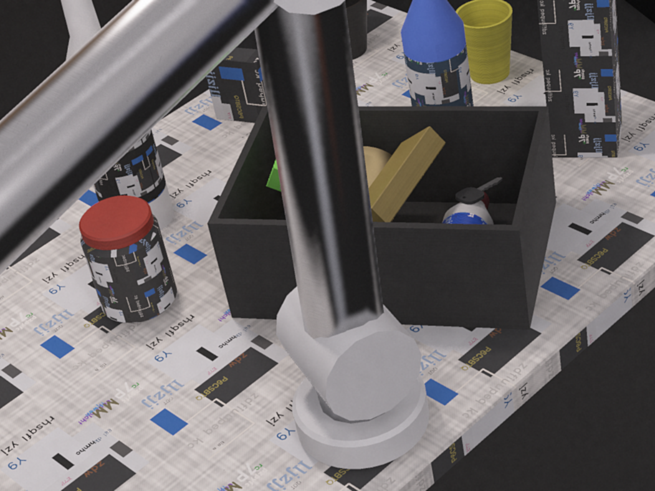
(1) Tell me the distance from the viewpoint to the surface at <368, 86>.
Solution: 185.3 cm or so.
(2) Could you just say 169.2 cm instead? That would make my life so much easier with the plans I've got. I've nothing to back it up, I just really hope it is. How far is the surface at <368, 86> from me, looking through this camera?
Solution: Approximately 185.3 cm.
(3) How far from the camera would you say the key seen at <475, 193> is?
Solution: It's 155.7 cm away.
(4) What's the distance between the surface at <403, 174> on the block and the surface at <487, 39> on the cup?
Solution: roughly 32.6 cm
